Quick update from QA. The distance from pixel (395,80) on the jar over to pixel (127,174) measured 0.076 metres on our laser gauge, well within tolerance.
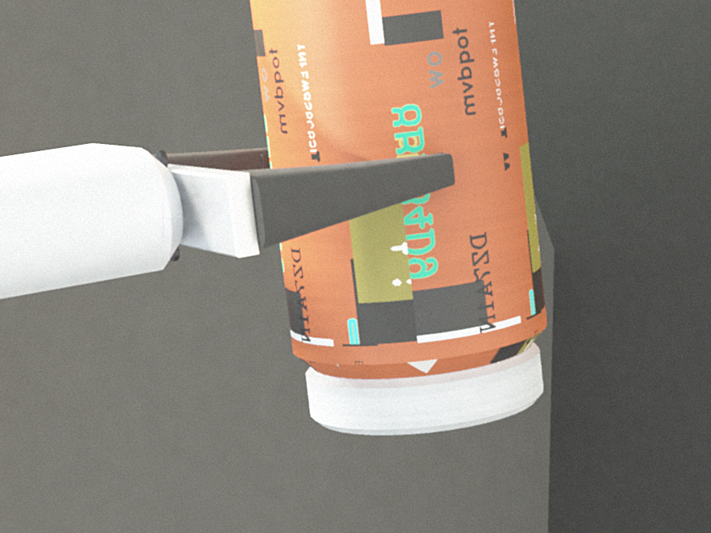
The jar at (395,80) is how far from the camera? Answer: 0.506 metres
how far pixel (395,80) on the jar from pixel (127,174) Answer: 0.076 metres
